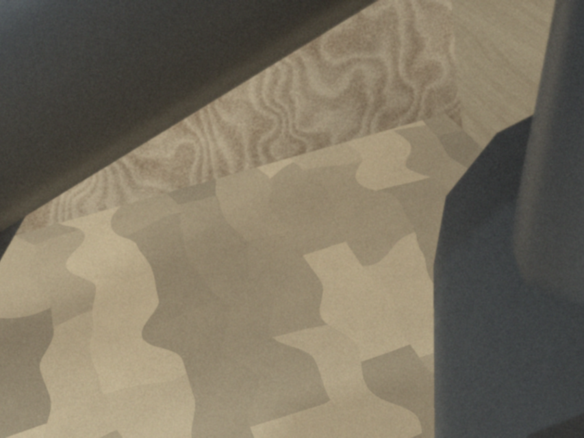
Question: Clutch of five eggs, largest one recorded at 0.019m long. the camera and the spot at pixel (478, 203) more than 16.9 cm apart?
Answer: Yes.

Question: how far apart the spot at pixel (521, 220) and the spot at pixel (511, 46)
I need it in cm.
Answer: 244.3 cm.

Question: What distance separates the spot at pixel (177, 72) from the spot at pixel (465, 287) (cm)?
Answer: 8.1 cm.

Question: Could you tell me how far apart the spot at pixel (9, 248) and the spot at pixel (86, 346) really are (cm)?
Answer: 14.1 cm.

